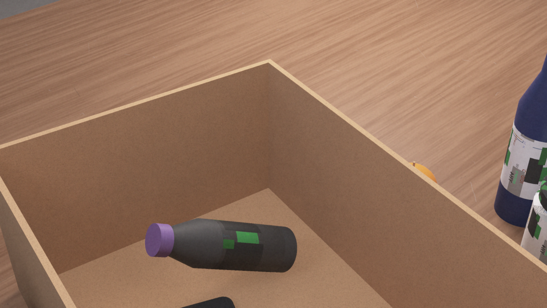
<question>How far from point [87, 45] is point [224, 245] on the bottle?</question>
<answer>Around 58.9 centimetres.</answer>
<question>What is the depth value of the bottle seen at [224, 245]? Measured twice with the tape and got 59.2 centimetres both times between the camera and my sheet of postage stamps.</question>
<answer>Its depth is about 67 centimetres.</answer>
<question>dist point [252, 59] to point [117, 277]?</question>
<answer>The distance is about 47.4 centimetres.</answer>
